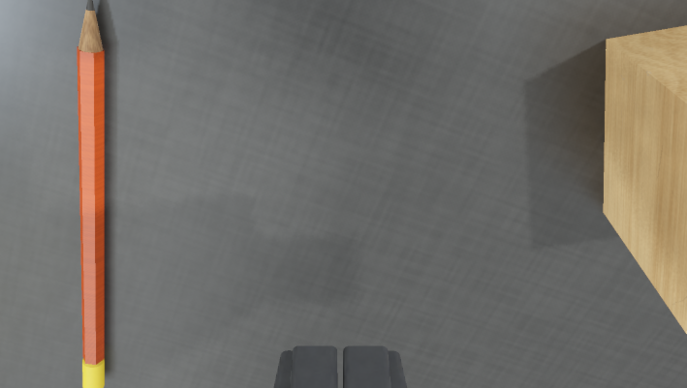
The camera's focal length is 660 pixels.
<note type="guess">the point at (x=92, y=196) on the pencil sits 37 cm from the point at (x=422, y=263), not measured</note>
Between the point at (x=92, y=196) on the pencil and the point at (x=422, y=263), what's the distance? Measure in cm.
About 10.2 cm.
